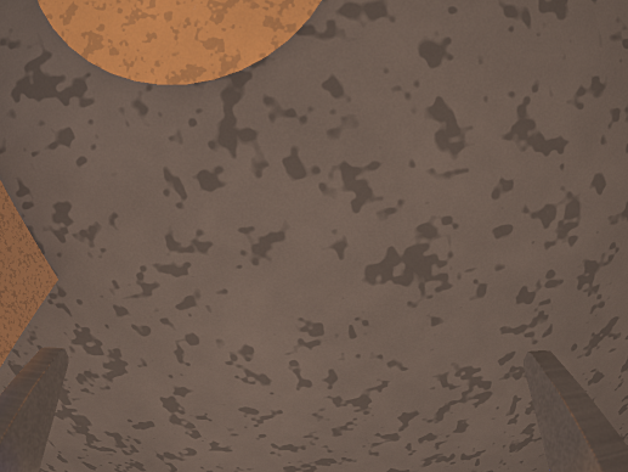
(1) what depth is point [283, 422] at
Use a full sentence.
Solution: The camera depth at point [283, 422] is 0.21 m.
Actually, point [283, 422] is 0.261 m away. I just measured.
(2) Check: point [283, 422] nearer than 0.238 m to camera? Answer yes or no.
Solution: no
